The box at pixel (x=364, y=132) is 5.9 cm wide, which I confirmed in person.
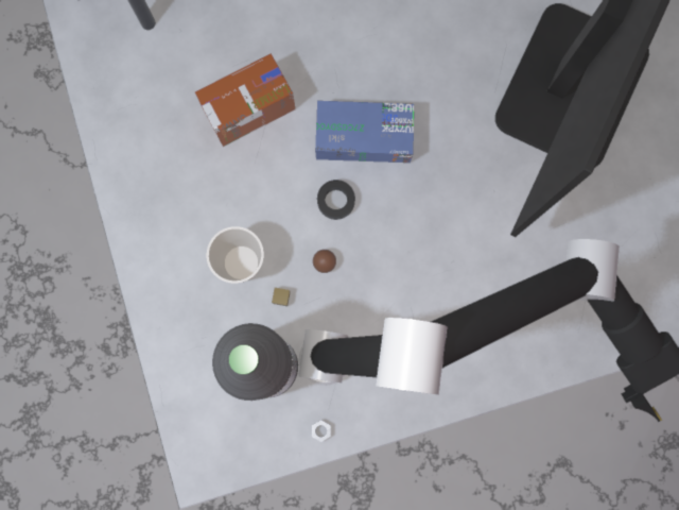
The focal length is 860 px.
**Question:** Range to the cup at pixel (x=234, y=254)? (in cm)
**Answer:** 87.9 cm.

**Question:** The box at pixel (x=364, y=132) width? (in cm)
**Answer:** 5.9 cm.

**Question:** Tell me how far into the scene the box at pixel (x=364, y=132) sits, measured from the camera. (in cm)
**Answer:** 86.5 cm.

